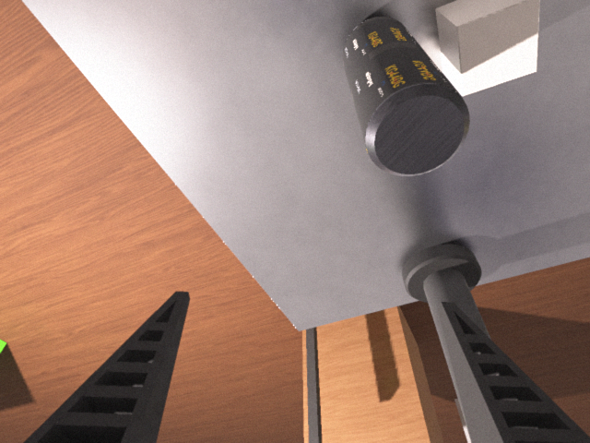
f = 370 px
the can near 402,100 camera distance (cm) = 17.7
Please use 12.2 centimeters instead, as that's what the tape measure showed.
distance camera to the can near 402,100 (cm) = 12.2
